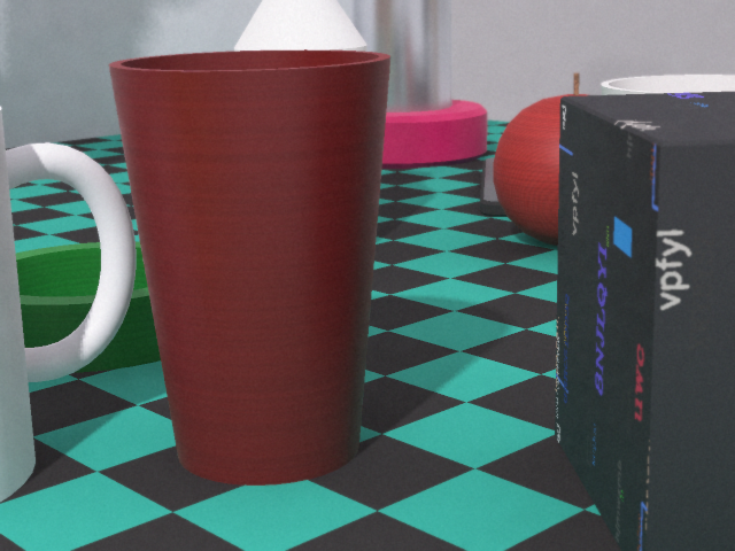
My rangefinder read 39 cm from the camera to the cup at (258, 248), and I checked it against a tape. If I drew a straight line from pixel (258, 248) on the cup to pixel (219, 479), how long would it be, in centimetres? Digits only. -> 8.8
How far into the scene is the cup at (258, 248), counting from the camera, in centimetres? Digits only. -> 39
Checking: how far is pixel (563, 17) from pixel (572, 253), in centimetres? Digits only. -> 475.7
